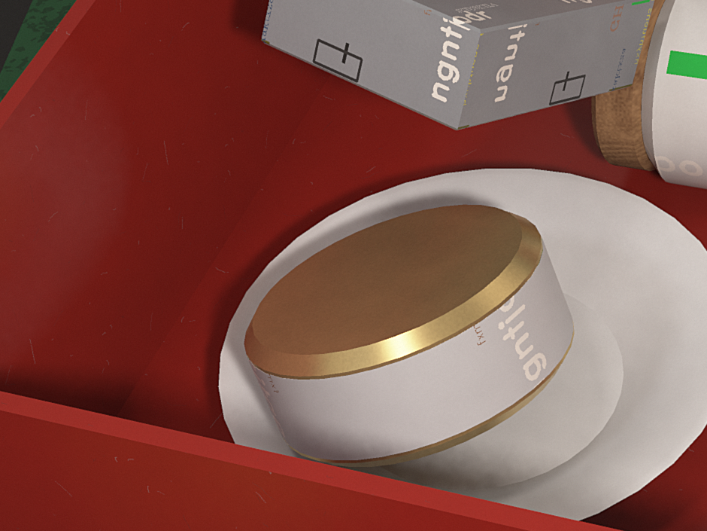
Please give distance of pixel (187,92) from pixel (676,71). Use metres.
roughly 0.141 meters
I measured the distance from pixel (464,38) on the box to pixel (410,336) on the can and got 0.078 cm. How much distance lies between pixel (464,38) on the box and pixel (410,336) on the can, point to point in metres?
0.078 cm can't be right. It looks like about 0.078 meters.
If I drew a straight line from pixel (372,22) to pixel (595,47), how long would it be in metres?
roughly 0.069 meters
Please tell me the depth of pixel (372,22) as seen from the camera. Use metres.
roughly 0.654 meters
